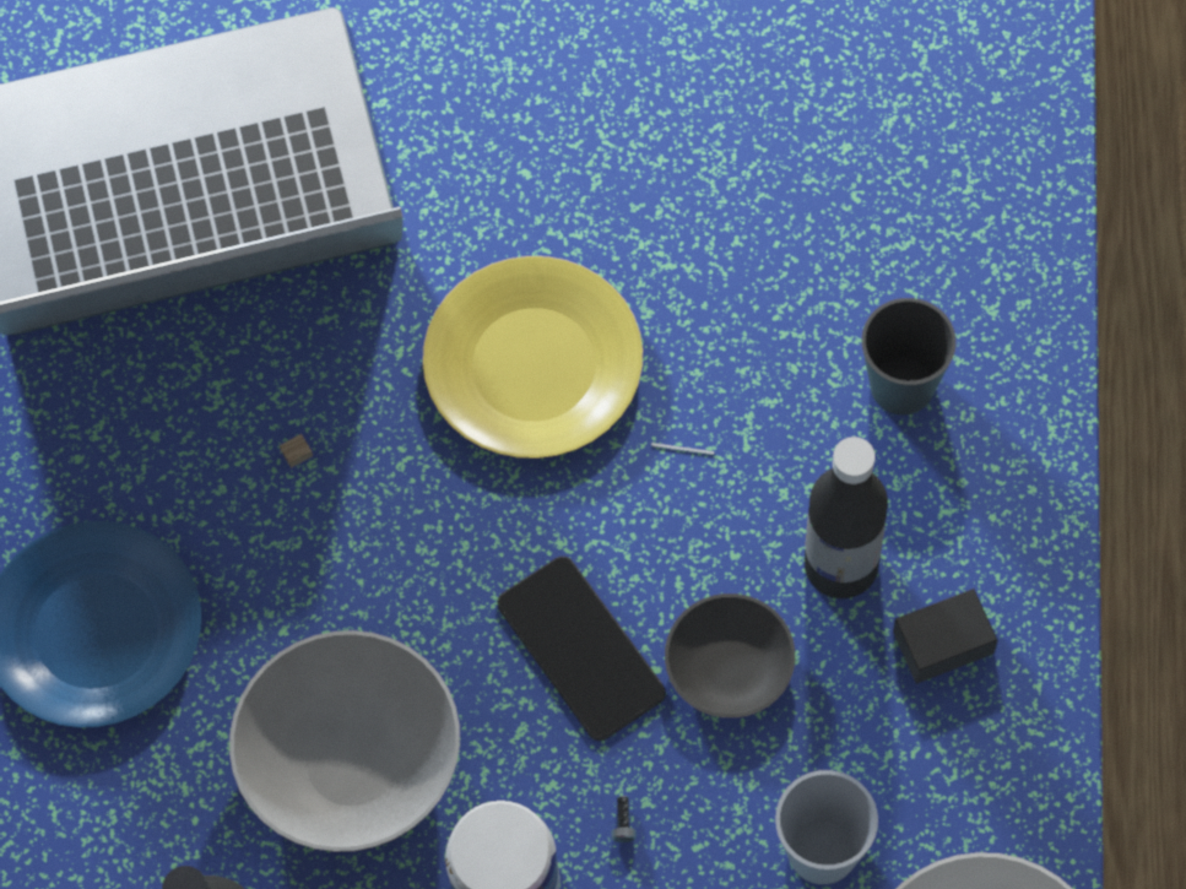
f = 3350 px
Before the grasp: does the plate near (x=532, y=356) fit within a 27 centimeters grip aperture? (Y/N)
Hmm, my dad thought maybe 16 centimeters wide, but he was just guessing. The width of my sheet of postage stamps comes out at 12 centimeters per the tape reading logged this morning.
Y.
